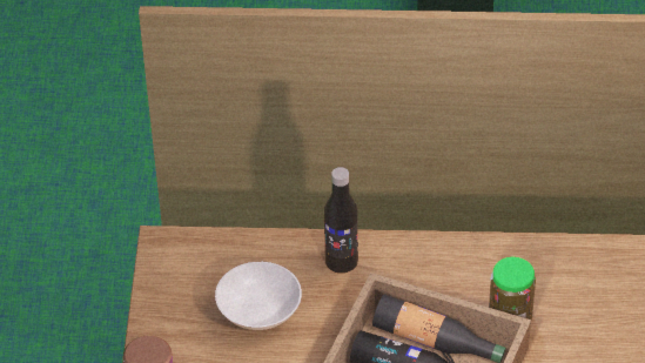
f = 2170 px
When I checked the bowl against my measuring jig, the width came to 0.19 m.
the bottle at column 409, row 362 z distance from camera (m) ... 4.71
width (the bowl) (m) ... 0.19
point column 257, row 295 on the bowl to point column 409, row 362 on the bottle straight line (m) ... 0.43
